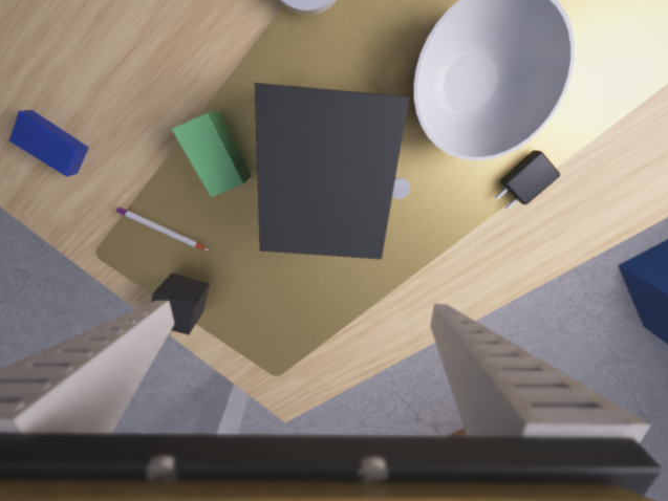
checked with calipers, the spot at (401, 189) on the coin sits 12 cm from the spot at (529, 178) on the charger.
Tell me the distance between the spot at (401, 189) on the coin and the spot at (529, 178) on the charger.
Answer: 12 cm
